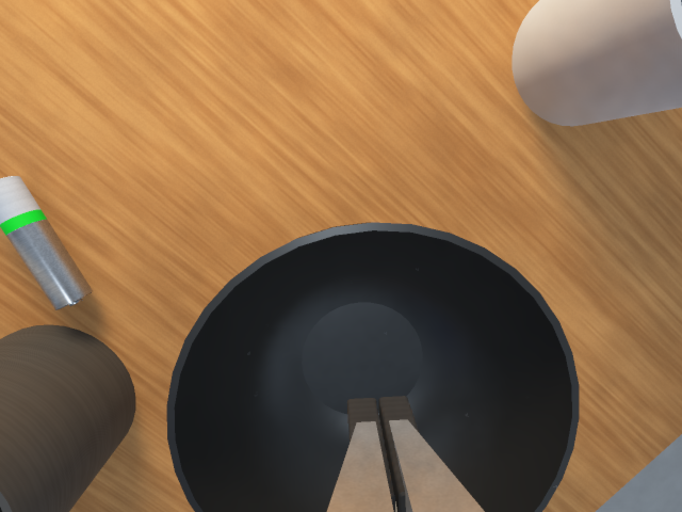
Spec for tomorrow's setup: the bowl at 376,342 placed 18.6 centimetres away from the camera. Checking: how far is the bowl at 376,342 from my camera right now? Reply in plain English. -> The depth is 23.1 centimetres.
